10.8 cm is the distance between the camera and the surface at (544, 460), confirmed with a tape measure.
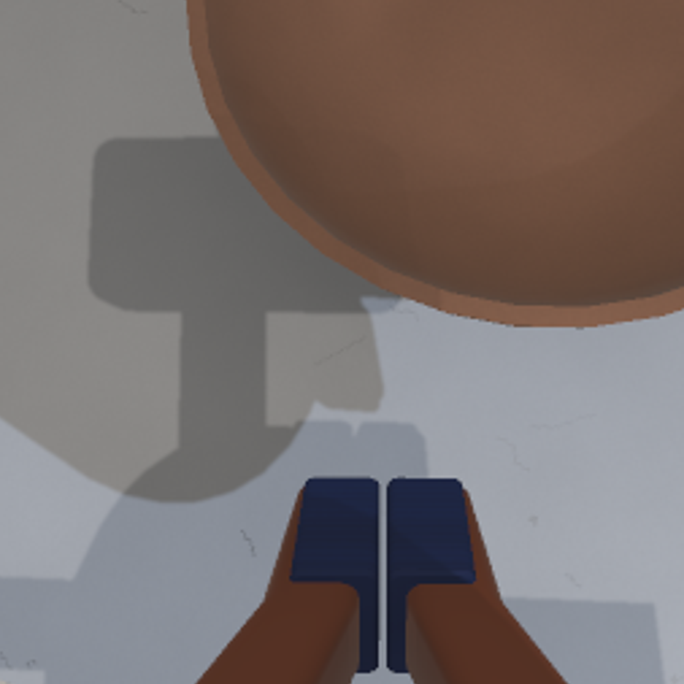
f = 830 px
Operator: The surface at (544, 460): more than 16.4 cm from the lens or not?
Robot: no
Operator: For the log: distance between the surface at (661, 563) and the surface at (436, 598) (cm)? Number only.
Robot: 4.7
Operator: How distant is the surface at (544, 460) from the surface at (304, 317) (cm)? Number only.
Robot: 3.8
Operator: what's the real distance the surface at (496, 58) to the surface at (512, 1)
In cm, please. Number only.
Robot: 0.9
